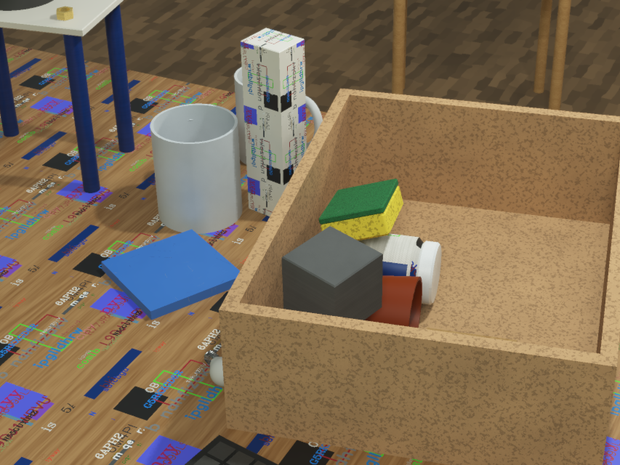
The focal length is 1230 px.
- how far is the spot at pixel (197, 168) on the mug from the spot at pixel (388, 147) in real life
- about 204 mm
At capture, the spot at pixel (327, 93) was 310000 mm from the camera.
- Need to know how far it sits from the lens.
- 310000 mm can't be right. It looks like about 3370 mm.
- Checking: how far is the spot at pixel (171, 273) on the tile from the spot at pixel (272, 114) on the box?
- about 187 mm
